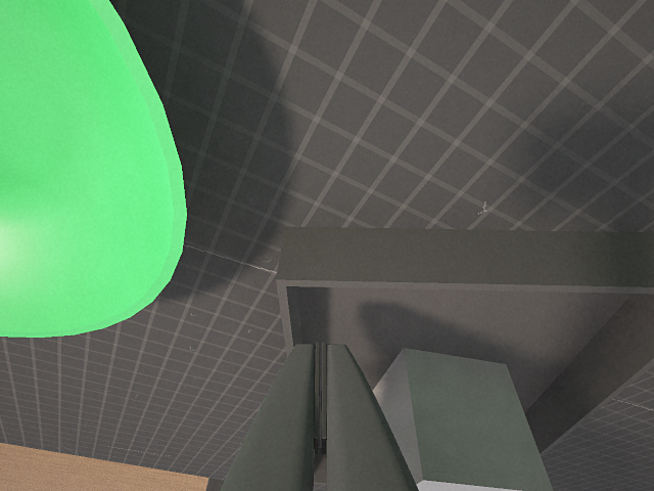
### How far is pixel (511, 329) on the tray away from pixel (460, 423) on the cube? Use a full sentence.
Measured in 3D, the distance from pixel (511, 329) on the tray to pixel (460, 423) on the cube is 4.8 cm.

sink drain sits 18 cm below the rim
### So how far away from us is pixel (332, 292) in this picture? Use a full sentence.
The camera is separated from pixel (332, 292) by 14.8 cm.

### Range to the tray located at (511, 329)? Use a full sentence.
Relative to the camera, the tray located at (511, 329) sits at a depth of 16.2 cm.

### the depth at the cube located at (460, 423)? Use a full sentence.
The cube located at (460, 423) sits 15.3 cm from the camera.

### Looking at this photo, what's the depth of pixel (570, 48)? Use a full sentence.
Along the camera's viewing axis, pixel (570, 48) is 8.7 cm out.

